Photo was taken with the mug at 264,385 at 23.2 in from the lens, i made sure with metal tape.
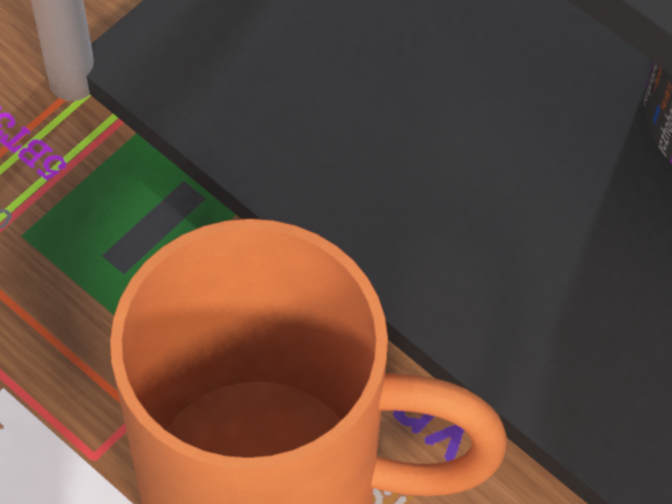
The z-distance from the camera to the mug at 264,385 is 23.2 in.
